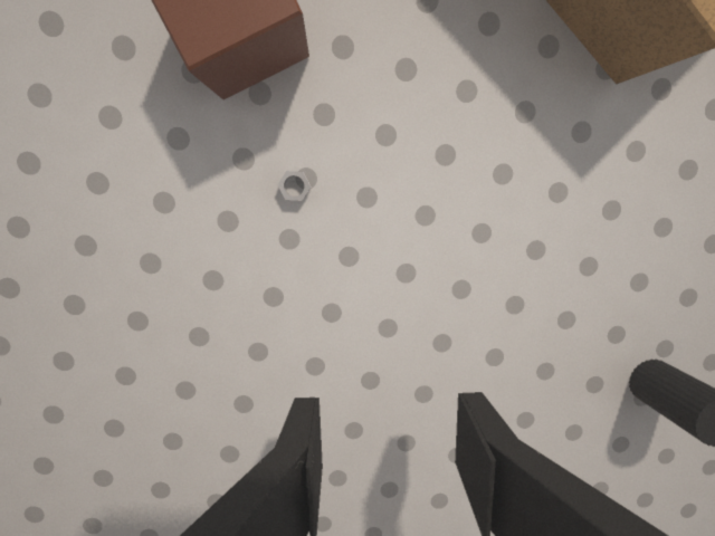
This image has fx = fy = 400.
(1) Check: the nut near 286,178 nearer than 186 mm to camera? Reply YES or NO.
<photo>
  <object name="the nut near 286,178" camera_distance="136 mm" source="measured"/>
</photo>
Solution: YES
